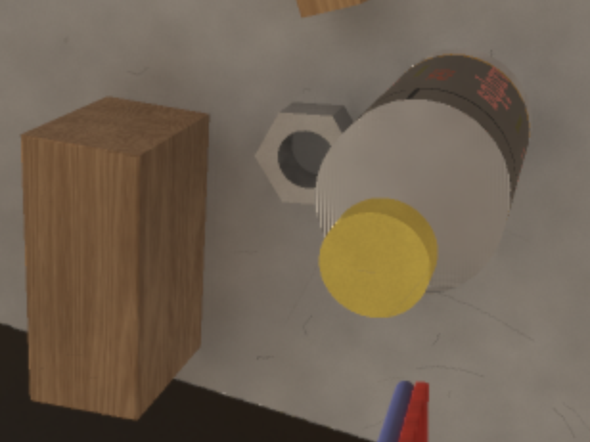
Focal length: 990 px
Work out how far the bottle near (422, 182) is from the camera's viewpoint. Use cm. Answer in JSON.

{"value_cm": 28}

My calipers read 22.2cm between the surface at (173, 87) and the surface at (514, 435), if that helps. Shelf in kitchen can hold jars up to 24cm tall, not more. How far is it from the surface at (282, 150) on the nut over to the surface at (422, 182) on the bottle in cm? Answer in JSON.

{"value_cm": 15.6}

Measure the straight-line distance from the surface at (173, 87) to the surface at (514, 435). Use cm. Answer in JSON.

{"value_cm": 22.2}

